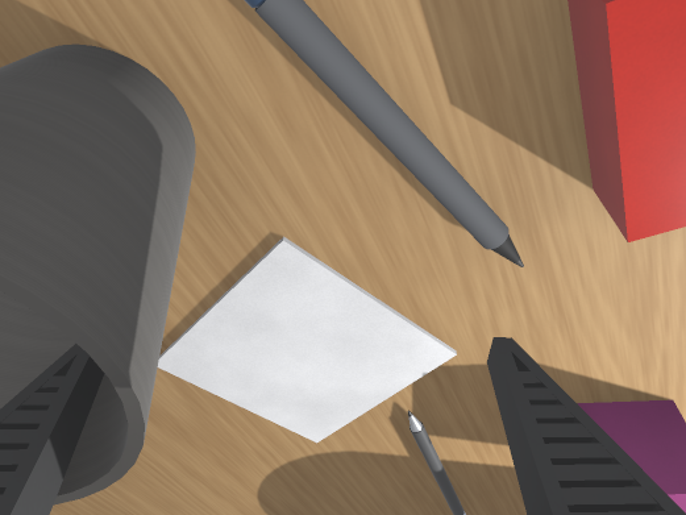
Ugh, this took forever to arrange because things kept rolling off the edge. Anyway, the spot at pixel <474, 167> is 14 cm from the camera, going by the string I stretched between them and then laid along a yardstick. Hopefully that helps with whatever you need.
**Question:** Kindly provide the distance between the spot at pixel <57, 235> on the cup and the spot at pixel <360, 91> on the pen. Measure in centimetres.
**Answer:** 7.2

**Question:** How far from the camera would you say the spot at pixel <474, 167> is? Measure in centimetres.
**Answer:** 14

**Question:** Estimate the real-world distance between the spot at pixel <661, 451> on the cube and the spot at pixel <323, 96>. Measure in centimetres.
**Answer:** 17.2

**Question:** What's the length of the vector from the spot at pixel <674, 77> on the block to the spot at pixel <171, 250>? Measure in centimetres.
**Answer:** 10.2

